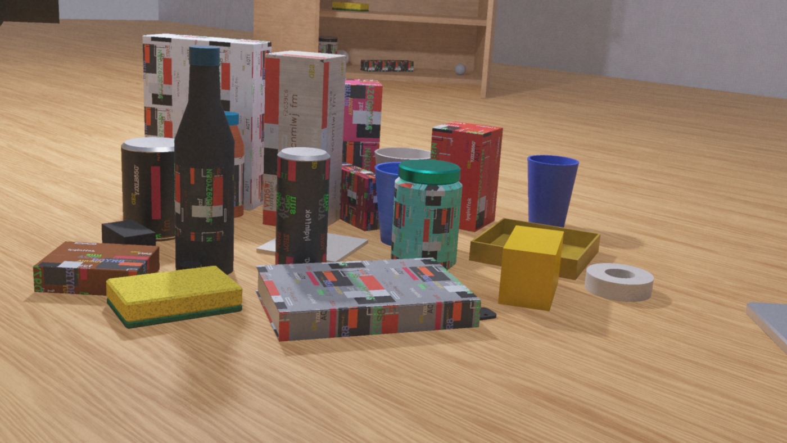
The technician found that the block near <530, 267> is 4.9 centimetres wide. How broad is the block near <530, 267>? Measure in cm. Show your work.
Physical size ≈ 4.9 cm (from the question)
No estimate is needed, so the answer is 4.9 cm.
